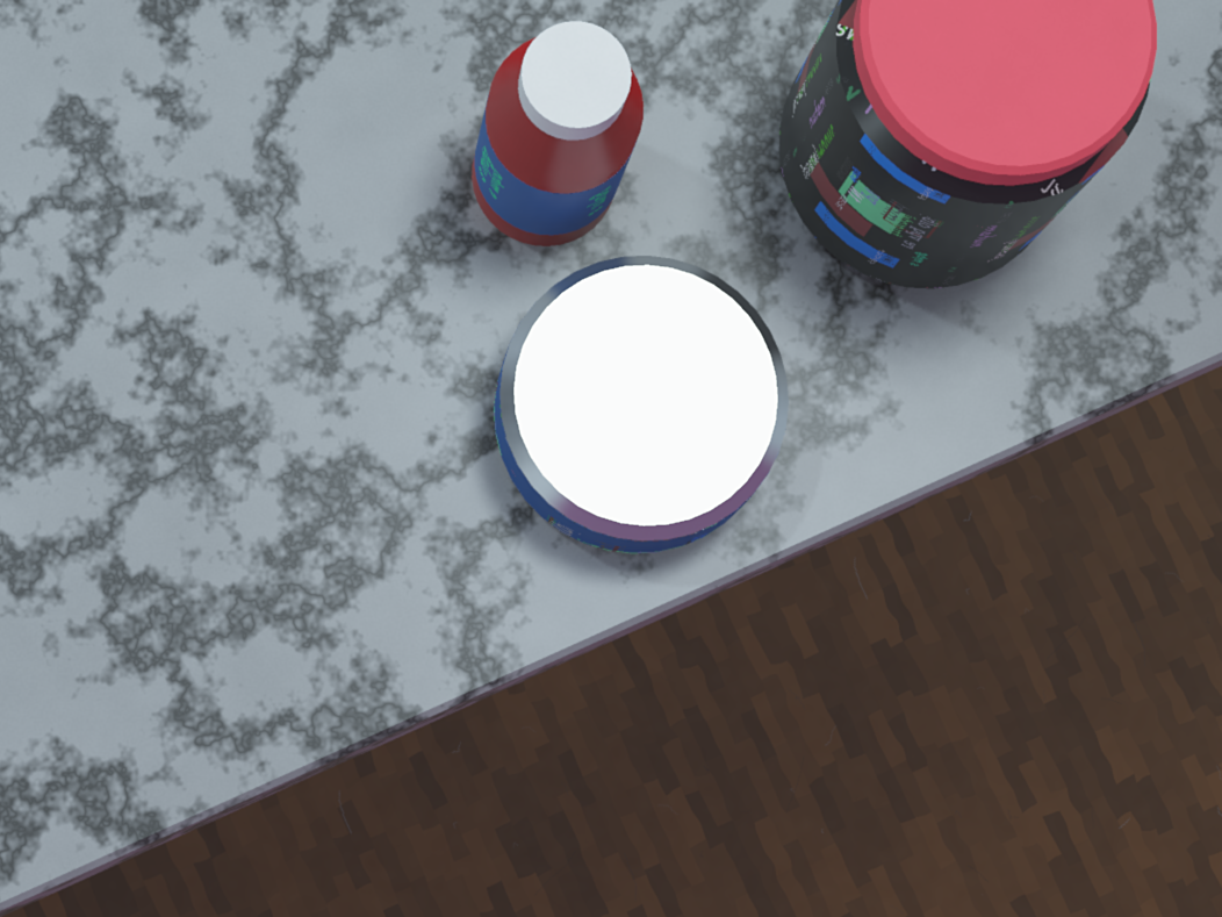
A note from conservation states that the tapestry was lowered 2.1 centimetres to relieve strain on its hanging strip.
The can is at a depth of 99.2 centimetres.
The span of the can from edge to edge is 8.4 centimetres.
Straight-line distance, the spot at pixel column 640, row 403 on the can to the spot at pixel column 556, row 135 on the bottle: 9.5 centimetres.
